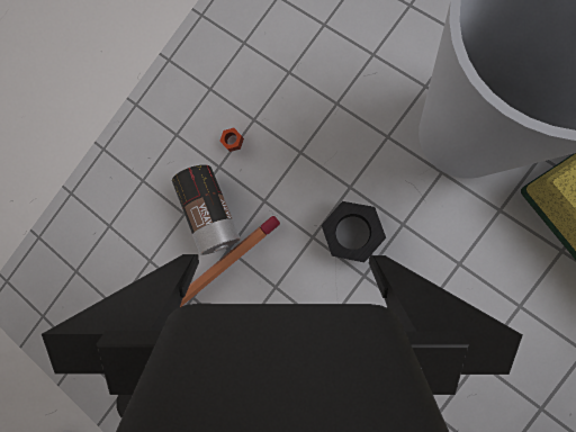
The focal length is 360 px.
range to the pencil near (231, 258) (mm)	223
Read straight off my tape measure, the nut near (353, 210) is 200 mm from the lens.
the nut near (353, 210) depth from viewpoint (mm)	200
